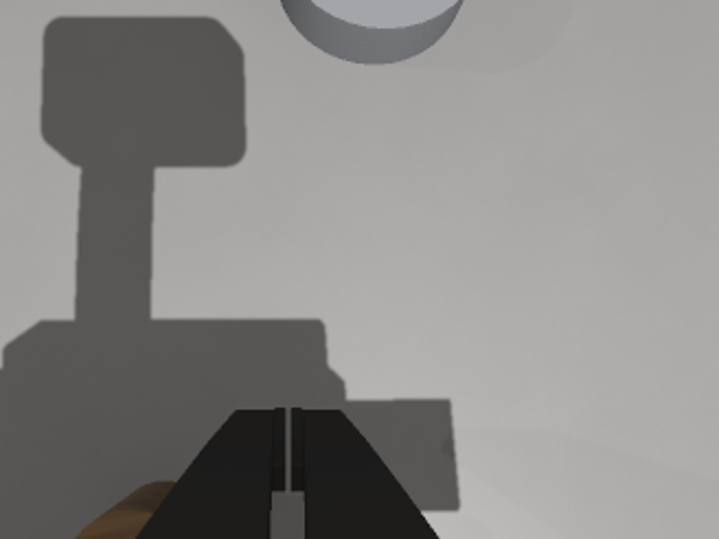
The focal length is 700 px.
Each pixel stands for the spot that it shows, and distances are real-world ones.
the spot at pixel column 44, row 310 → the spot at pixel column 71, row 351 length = 12 millimetres.
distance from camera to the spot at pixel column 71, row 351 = 163 millimetres.
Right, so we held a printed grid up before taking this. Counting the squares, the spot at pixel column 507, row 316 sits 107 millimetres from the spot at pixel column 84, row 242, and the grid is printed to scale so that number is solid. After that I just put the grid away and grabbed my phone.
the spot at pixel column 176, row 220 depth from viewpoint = 171 millimetres.
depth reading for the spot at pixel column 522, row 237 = 182 millimetres.
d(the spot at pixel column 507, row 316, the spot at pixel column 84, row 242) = 107 millimetres.
